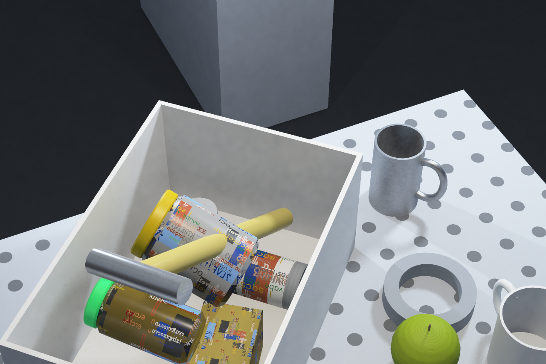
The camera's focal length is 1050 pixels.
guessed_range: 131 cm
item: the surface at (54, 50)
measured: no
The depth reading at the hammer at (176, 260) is 106 cm.
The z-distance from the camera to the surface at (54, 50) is 294 cm.
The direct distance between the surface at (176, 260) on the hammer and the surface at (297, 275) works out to 22 cm.
